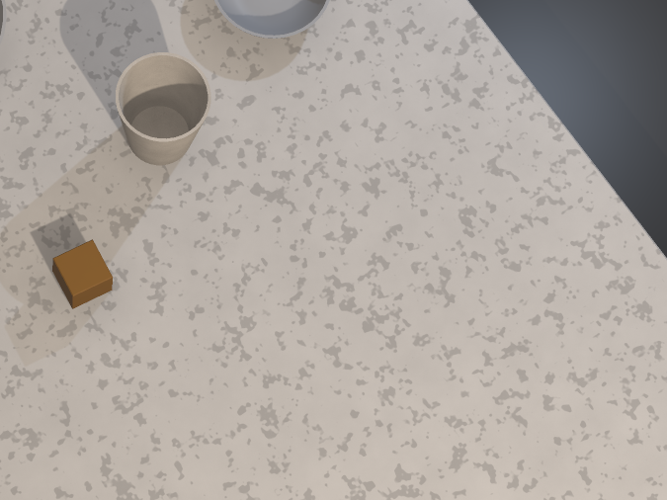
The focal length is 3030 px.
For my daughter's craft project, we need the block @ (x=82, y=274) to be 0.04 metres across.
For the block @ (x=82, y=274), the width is 0.05 metres.
